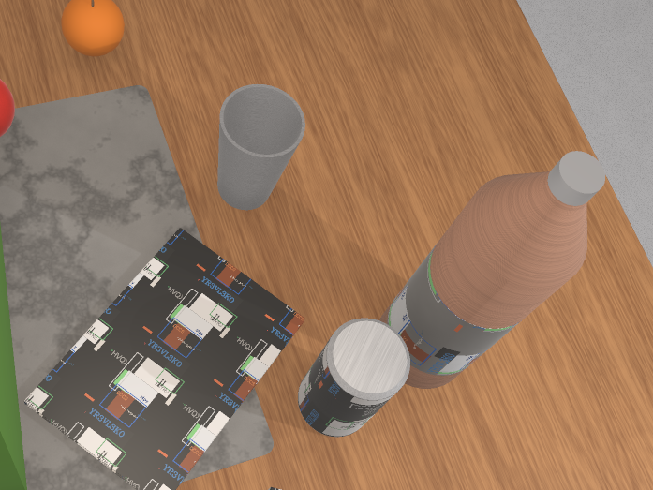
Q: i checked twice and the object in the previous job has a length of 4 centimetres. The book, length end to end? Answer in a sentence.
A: It comes to about 20.8 centimetres.
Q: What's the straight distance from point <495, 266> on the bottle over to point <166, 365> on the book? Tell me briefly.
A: About 30.4 centimetres.
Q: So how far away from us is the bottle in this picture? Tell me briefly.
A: 60 centimetres, roughly.
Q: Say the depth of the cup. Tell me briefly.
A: About 82.5 centimetres.
